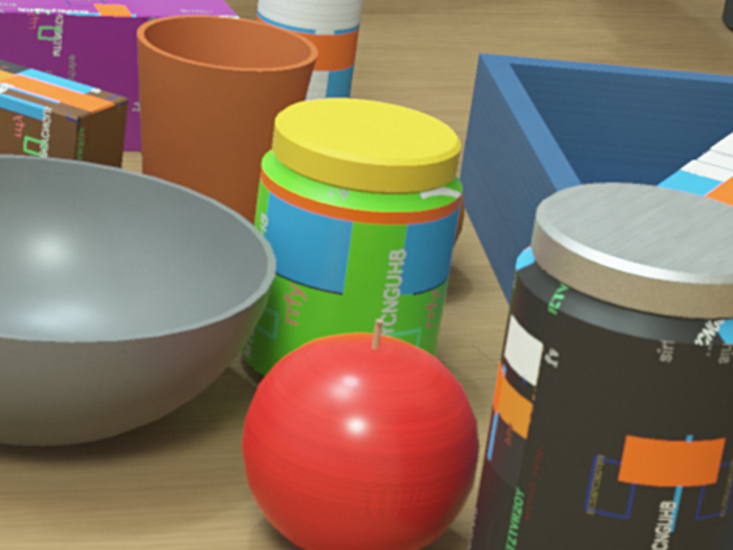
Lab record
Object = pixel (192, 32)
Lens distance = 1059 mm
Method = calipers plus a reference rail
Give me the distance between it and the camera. 1059 mm
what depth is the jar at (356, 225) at approximately 876 mm
